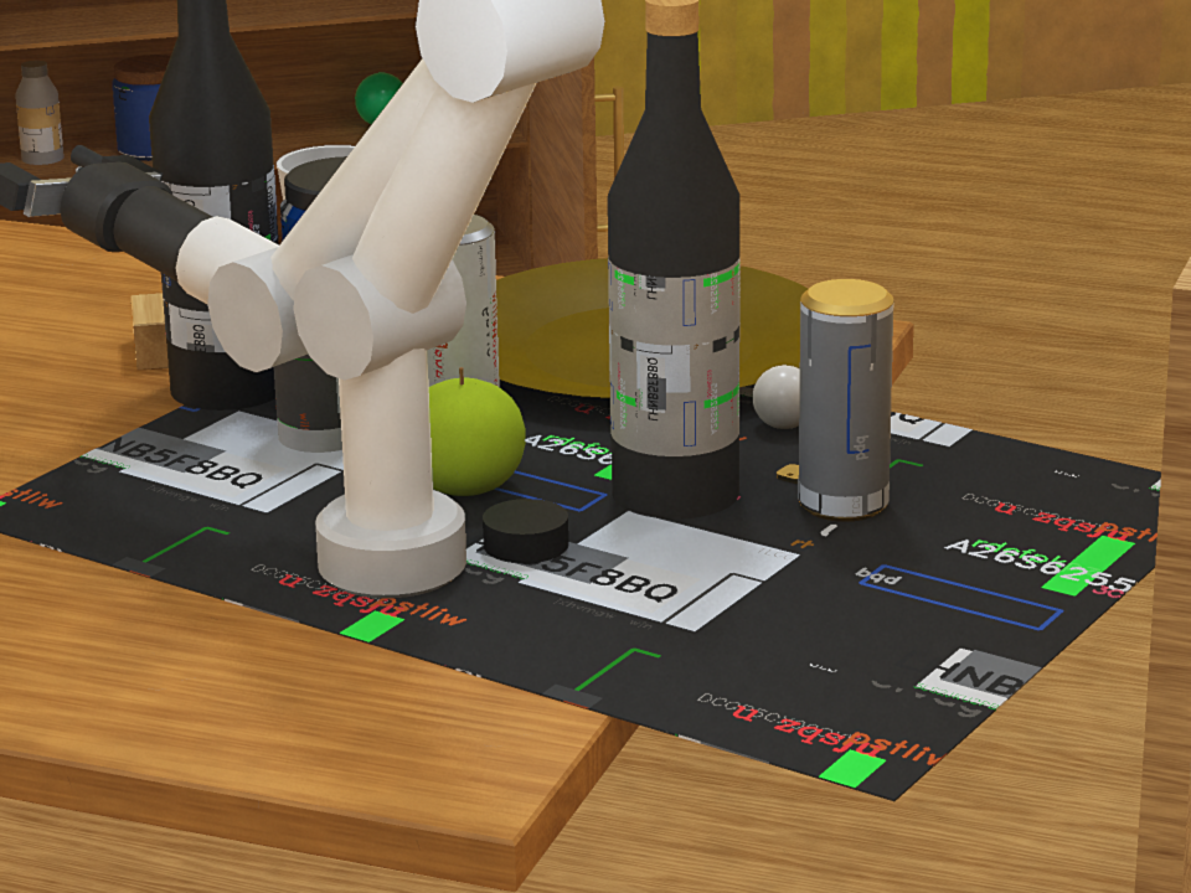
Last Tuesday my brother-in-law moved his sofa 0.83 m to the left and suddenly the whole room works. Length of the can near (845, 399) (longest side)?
0.14 m.

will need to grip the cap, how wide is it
0.05 m.

